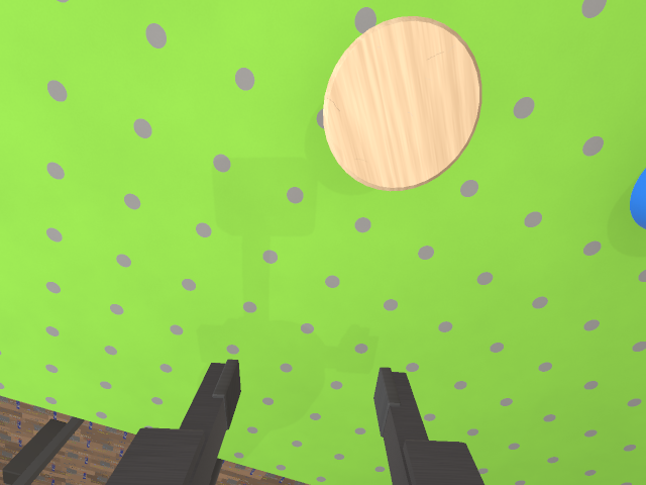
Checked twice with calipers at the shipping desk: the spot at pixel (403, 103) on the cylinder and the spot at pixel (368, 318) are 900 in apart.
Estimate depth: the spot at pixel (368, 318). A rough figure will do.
~7 in
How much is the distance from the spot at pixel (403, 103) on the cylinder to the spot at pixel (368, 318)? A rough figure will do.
900 in can't be right. It looks like about 5 in.
